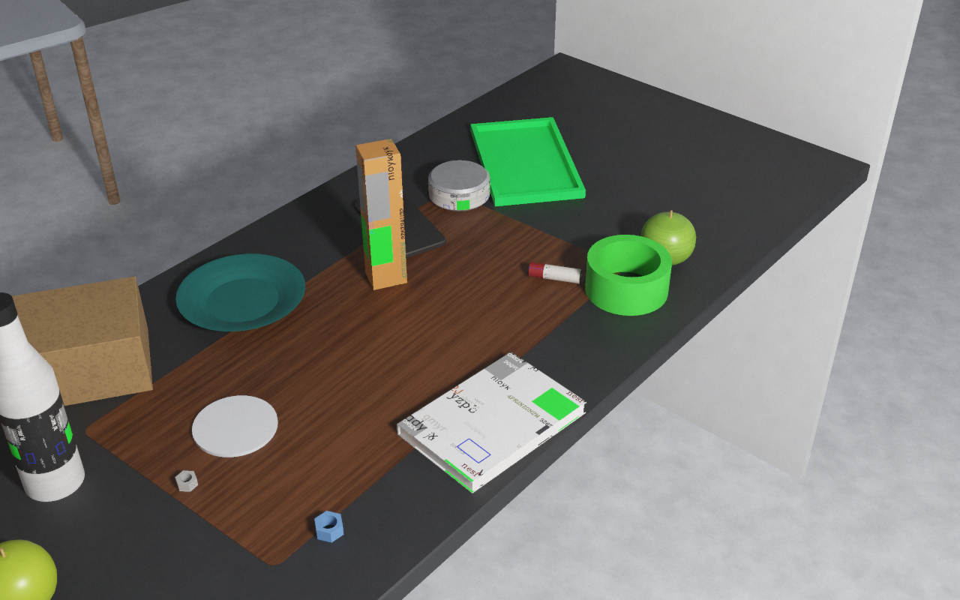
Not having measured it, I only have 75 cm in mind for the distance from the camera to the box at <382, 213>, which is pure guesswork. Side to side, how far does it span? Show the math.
Distance from the camera ≈ 136.4 cm
Endpoints: (361, 216), (402, 212)
Span in the image = √((402 − 361)² + (216 − 212)²) = 41 px
Focal length ≈ 1140 px
Actual span = distance from the camera × span in the image / focal length = 136.4 × 41 / 1140 = 4.9 cm
